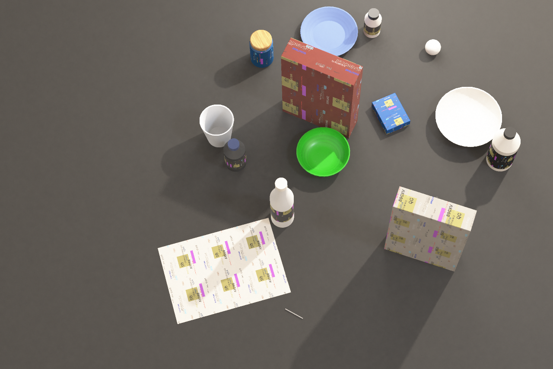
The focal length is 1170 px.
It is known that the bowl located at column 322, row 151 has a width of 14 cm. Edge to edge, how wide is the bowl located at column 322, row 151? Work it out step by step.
True span = 14.0 cm (given)
Answer: 14.0 cm
